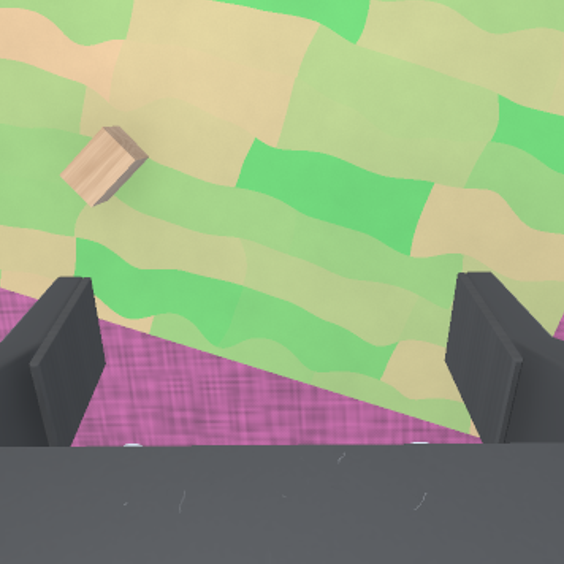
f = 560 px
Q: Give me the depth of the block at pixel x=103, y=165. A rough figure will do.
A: It's 26 cm away.
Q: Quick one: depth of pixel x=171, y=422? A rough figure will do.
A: 32 cm or so.
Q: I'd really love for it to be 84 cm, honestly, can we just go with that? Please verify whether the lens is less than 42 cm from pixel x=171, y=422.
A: Yes.
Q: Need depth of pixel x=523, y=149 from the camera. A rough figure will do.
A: Its depth is about 26 cm.
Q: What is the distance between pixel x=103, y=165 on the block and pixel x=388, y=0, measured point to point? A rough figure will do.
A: They're about 15 cm apart.
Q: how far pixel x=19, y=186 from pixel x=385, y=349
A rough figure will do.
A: Just about 21 cm.
